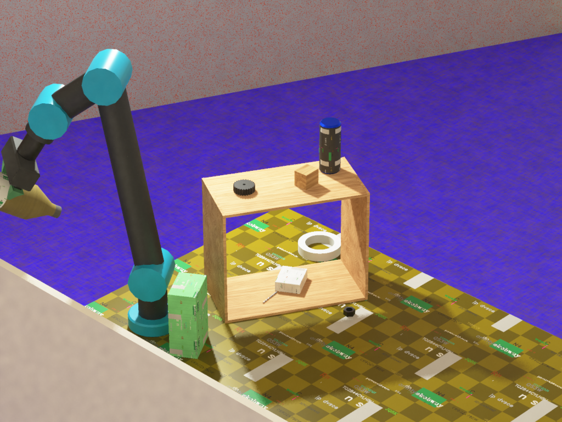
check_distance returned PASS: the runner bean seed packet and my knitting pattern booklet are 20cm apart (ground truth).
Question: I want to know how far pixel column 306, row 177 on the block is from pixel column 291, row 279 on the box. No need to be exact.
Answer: 31cm.

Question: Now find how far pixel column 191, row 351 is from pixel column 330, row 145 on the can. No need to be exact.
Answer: 61cm.

